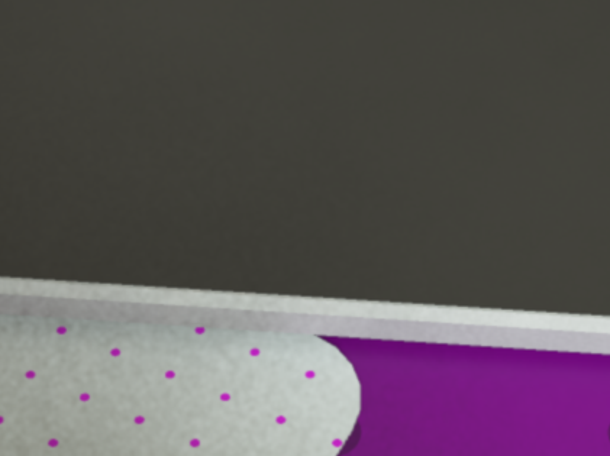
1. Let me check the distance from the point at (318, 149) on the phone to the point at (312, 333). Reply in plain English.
About 1.2 inches, straight-line.
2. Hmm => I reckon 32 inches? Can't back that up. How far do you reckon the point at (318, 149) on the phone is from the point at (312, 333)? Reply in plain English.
Looks like 1.2 inches.
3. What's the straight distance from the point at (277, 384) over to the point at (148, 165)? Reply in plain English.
Somewhere around 1.6 inches.
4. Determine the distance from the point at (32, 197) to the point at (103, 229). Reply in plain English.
0.5 inches
